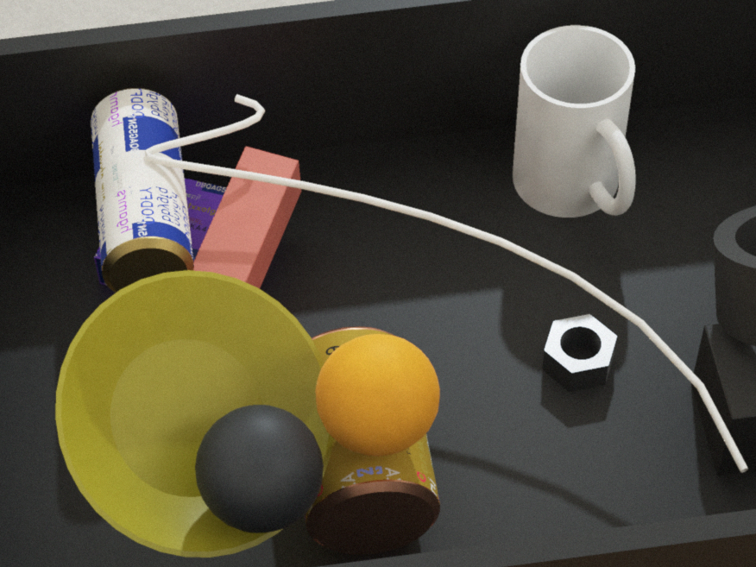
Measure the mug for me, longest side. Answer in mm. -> Roughly 119 mm.
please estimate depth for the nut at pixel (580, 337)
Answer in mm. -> Roughly 1114 mm.
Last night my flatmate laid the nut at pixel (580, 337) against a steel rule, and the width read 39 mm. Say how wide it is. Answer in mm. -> 39 mm.
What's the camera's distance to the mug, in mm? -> Roughly 1105 mm.
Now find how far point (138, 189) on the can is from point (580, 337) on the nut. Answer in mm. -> Roughly 274 mm.
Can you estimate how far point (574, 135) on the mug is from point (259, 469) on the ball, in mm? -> Roughly 317 mm.
